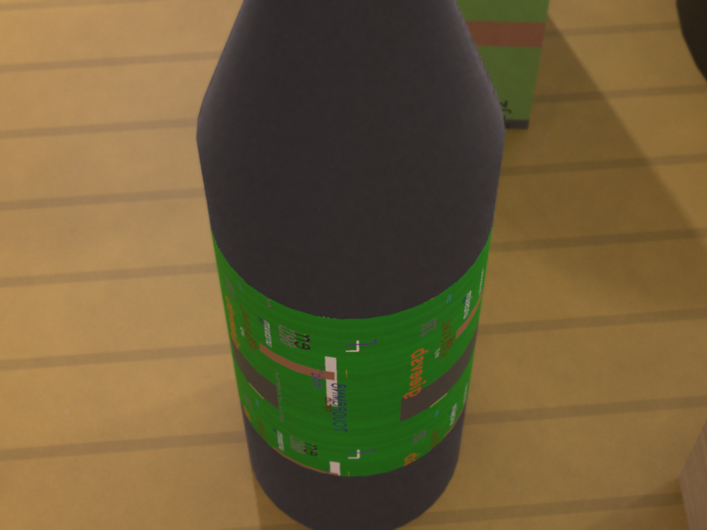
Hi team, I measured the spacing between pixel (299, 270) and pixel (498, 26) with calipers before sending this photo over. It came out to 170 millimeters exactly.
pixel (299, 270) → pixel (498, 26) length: 170 millimeters
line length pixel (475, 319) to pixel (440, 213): 60 millimeters
